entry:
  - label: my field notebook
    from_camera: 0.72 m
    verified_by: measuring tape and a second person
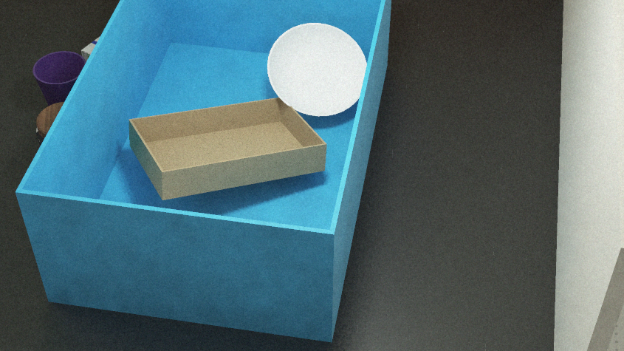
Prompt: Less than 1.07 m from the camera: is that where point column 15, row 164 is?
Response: No

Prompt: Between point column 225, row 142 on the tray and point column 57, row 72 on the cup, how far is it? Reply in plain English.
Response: Straight-line distance, point column 57, row 72 on the cup to point column 225, row 142 on the tray: 0.33 m.

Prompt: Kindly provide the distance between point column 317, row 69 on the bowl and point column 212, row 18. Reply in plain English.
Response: Measured in 3D, the distance from point column 317, row 69 on the bowl to point column 212, row 18 is 0.22 m.

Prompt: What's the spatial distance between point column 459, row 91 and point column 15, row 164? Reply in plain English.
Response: Going straight from point column 459, row 91 to point column 15, row 164 covers 0.75 m.

